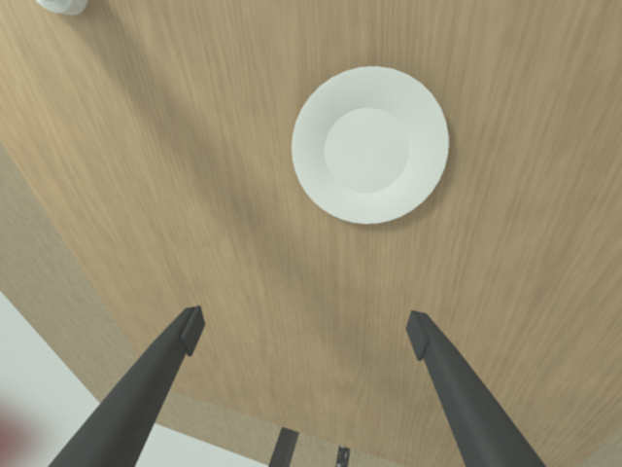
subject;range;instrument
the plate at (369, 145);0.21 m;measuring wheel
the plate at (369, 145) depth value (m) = 0.21
